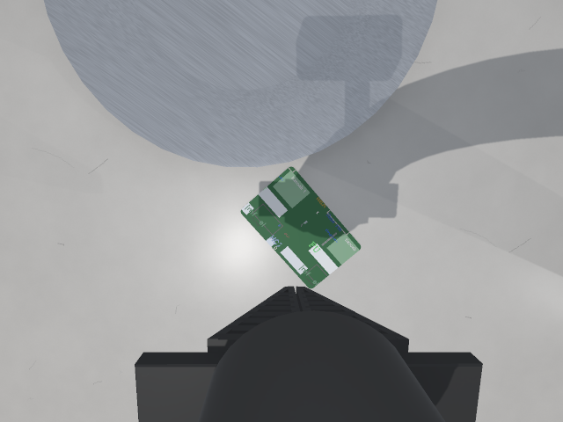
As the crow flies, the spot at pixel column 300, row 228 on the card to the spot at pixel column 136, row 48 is 17.3 cm.
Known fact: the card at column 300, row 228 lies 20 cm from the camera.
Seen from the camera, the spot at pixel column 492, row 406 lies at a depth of 22.1 cm.
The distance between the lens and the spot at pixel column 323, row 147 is 18 cm.
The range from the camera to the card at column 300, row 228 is 20 cm.
